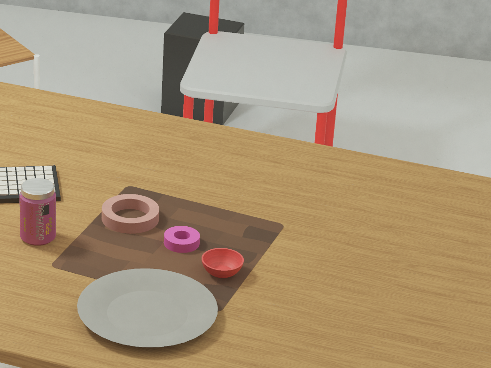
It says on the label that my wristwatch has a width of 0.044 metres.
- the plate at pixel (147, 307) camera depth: 2.8 metres
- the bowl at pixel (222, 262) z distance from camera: 3 metres
